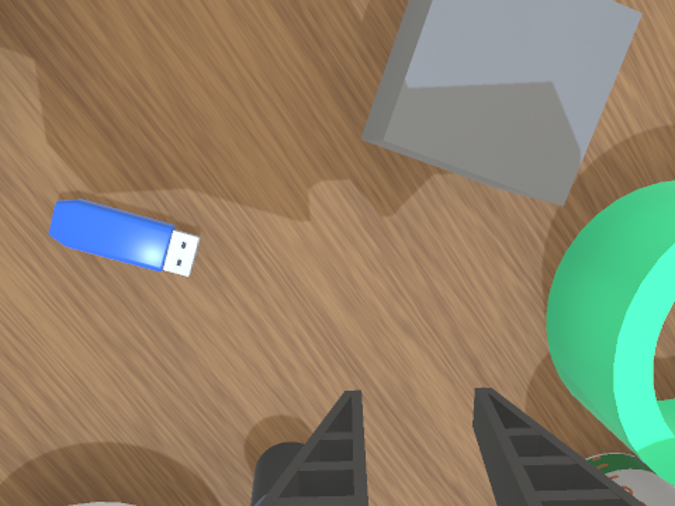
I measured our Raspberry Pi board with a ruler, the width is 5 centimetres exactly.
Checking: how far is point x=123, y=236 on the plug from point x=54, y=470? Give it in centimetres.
Approximately 9.4 centimetres.
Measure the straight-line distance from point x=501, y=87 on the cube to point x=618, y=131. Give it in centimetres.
Approximately 8.3 centimetres.
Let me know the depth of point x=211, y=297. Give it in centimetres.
Approximately 20.7 centimetres.
